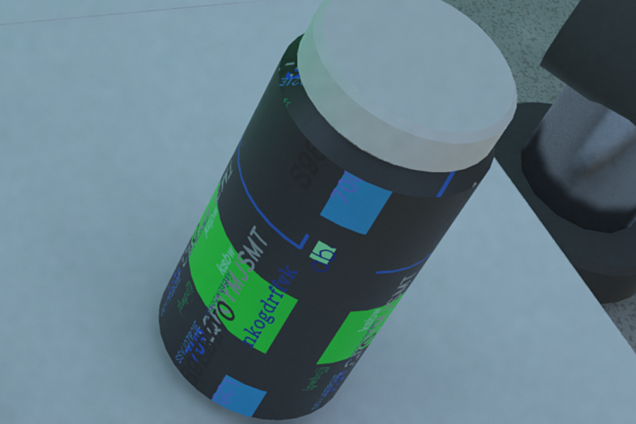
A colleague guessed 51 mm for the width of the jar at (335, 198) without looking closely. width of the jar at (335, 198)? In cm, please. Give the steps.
Depth ≈ 41.1 cm
Opposite edges: (233, 153), (431, 254)
Size in pixels = sqrt((431 - 233)^2 + (254 - 153)^2) = 222 px
Focal length ≈ 1480 px
Actual size = depth * size in pixels / focal length = 41.1 * 222 / 1480 = 6.2 cm
